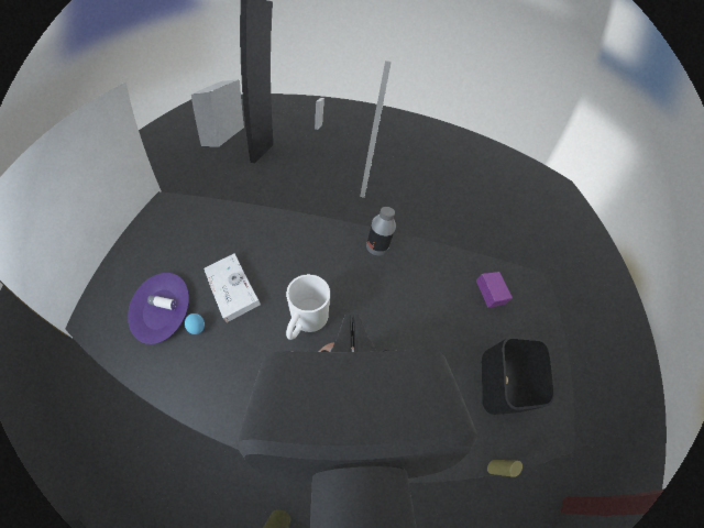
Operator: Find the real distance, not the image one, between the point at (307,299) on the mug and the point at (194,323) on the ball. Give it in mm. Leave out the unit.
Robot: 225
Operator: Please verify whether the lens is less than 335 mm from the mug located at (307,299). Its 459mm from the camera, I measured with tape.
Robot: no
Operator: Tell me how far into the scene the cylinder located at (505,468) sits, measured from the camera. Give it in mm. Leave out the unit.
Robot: 240
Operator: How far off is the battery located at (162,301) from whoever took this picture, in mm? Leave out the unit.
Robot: 381
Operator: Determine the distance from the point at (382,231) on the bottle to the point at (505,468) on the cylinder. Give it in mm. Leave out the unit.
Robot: 522
